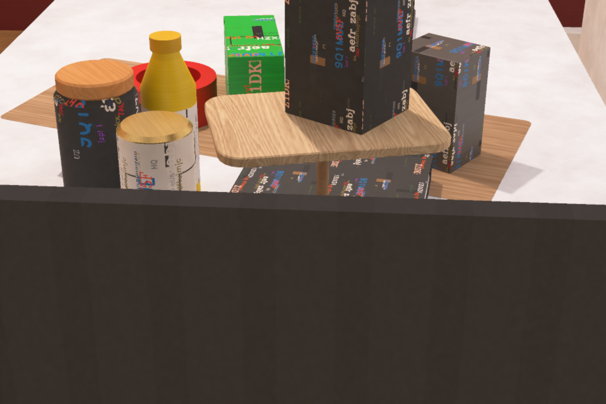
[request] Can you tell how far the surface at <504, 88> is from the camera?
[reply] 1.29 meters
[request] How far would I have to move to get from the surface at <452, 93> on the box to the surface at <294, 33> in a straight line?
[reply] 0.306 meters
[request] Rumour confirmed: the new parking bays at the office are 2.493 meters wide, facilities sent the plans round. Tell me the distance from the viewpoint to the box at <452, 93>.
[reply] 1.023 meters
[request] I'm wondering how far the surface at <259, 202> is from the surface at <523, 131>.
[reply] 0.639 meters
